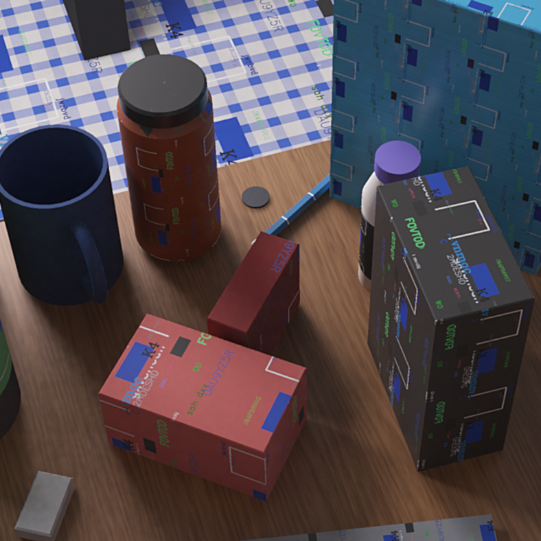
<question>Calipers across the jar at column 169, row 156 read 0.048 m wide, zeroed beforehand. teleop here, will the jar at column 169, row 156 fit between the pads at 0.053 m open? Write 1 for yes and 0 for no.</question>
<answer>1</answer>
